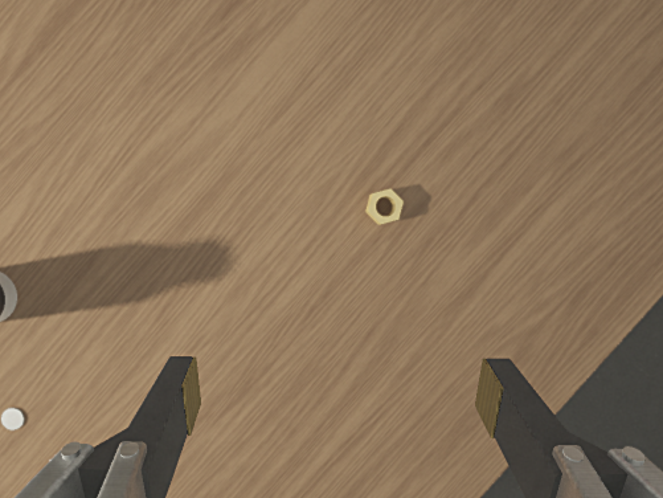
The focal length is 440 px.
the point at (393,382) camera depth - 38.1 cm
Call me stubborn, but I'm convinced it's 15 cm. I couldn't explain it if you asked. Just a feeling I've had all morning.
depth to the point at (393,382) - 38.1 cm
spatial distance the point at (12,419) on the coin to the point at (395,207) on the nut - 36.6 cm
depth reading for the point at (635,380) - 132.2 cm
